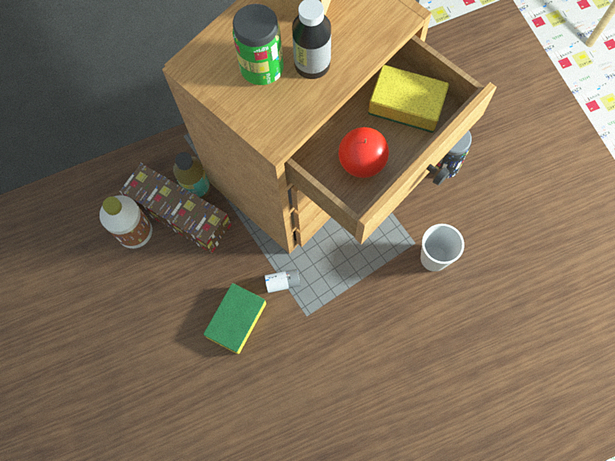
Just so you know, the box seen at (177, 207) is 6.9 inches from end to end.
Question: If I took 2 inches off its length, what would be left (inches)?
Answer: 4.9

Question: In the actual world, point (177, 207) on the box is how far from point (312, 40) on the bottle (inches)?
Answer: 16.9

